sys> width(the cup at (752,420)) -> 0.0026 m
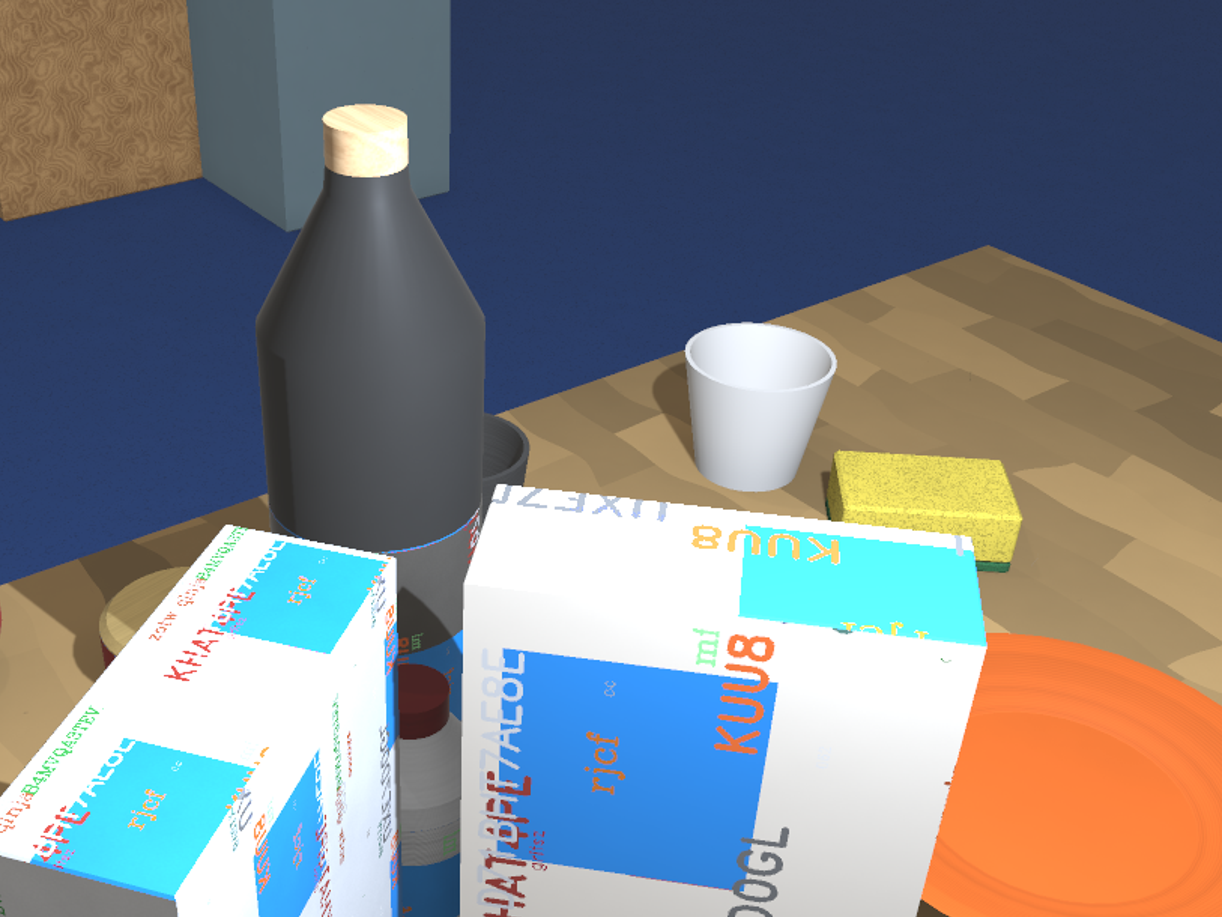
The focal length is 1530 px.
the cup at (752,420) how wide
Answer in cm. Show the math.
0.0026 m can't be right, so I'll go by the picture.
Depth ≈ 90.3 cm
Edges: (690, 407), (821, 407)
Size in pixels = 821 - 690 = 131 px
Physical size = depth * size in pixels / focal length = 90.3 * 131 / 1530 = 7.7 cm
